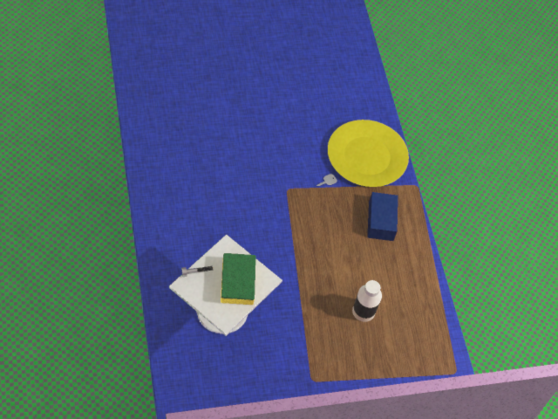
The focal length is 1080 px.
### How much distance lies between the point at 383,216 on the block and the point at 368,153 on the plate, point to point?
0.6 ft.

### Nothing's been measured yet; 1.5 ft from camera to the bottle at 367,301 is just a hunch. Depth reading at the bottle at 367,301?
7.1 ft.

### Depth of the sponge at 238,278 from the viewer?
6.8 ft.

